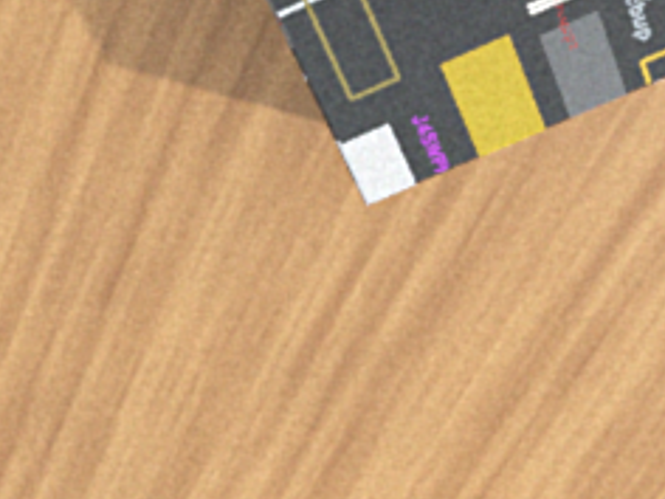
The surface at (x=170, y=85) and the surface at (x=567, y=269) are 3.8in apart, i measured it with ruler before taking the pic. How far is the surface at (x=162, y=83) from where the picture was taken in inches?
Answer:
10.7
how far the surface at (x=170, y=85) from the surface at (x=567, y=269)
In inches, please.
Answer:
3.8
